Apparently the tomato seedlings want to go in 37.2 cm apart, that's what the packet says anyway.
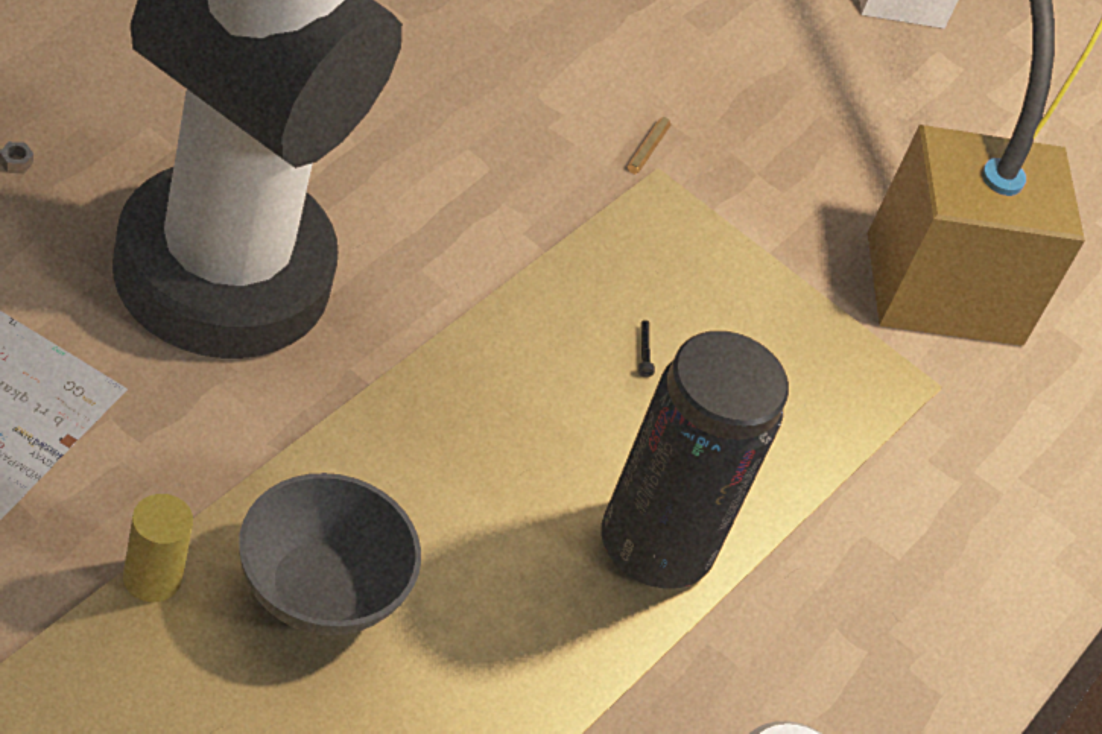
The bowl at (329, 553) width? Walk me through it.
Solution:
Depth: about 120.6 cm
Endpoints: (240, 553), (420, 553)
Apparent size = 420 - 240 = 180 px
Focal length: about 2450 px
Actual size = depth * apparent size / focal length = 120.6 * 180 / 2450 = 8.9 cm
